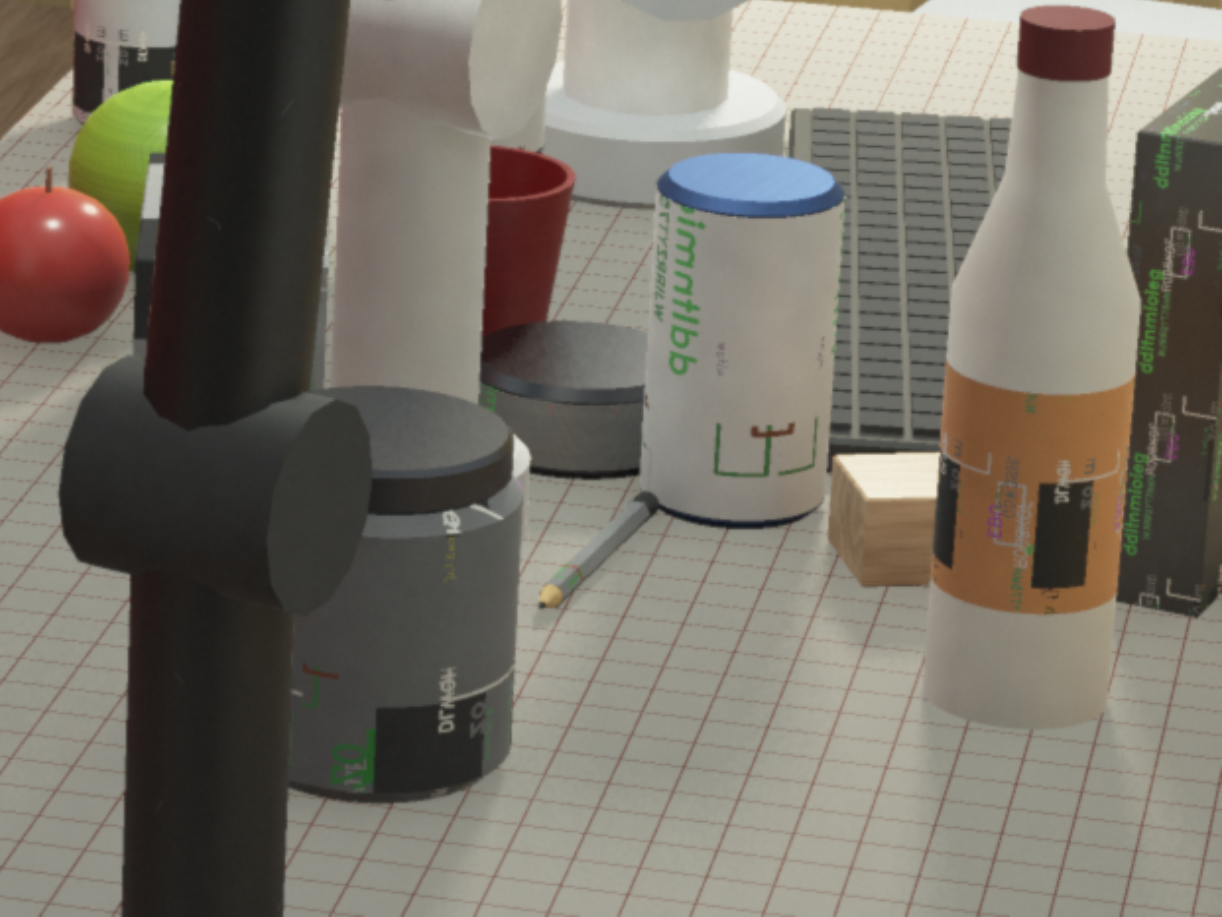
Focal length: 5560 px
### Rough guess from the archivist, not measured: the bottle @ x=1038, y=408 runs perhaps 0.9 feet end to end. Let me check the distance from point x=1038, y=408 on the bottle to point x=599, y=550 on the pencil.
About 0.7 feet

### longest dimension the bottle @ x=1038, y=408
About 0.8 feet

